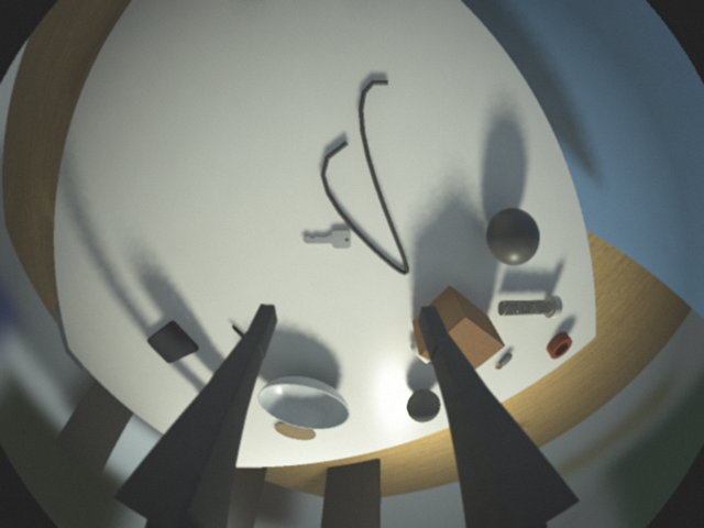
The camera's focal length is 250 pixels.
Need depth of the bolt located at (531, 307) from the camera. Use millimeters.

approx. 249 millimetres

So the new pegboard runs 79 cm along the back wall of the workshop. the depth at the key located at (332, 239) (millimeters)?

approx. 243 millimetres

